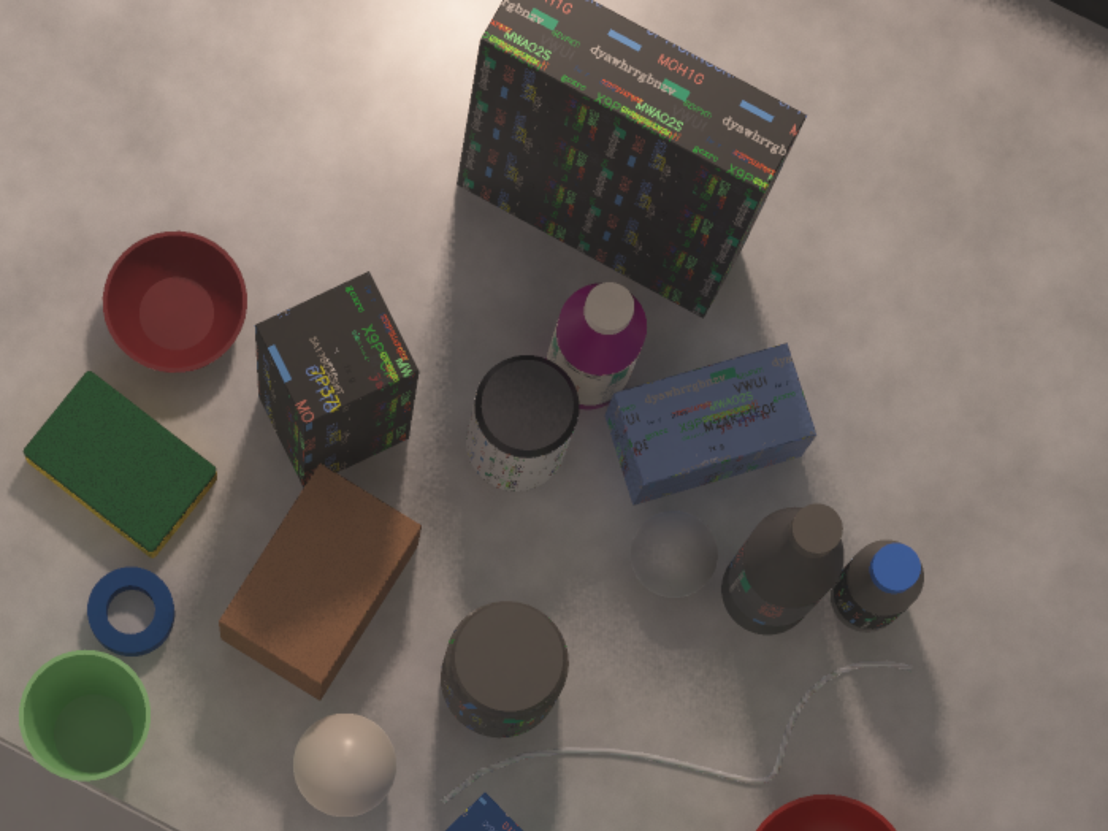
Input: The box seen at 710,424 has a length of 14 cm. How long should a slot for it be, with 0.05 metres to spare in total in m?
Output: 0.19 metres.
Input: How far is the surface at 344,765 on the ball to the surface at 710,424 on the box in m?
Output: 0.36 metres.
